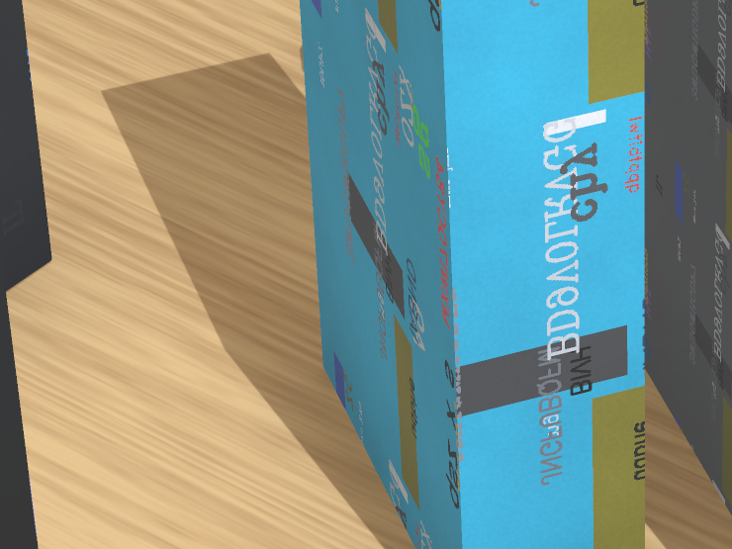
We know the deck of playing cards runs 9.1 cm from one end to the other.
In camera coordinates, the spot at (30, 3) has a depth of 97.4 cm.
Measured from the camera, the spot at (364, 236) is 79.7 cm away.
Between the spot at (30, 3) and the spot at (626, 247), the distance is 26.8 cm.
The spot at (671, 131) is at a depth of 80.2 cm.
